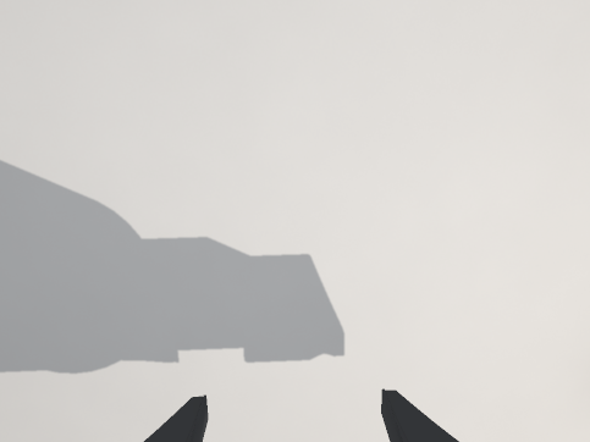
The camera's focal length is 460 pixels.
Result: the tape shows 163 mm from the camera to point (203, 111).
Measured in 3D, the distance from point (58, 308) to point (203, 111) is 96 mm.
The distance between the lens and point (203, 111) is 163 mm.
